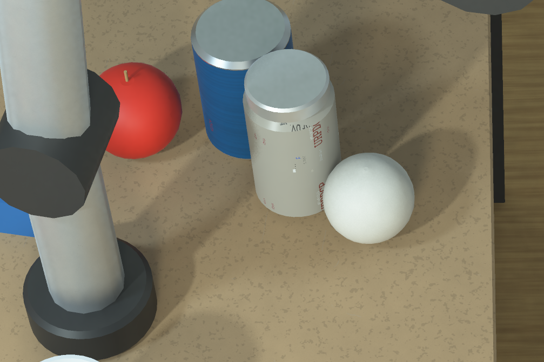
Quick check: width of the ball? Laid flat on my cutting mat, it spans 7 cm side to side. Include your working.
Physical span: about 7.0 cm (as stated)
No estimate is needed, so the answer is 7.0 cm.
